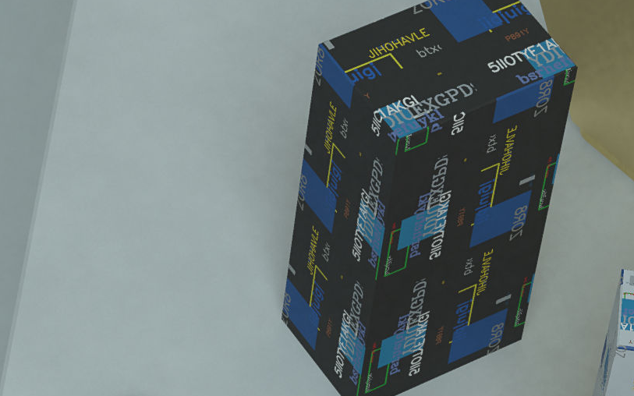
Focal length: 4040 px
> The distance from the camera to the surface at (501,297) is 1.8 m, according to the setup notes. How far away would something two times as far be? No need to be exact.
3.6 m
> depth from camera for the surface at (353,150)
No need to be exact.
1.7 m
